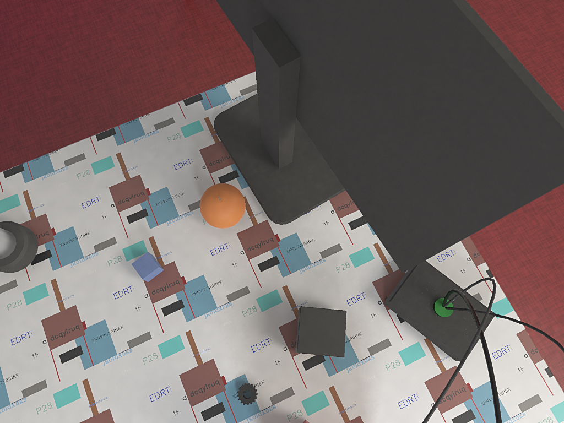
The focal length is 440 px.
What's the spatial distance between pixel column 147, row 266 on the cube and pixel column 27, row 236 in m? 0.185 metres
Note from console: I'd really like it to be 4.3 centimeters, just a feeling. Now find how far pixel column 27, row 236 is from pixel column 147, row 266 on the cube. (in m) 0.185 metres
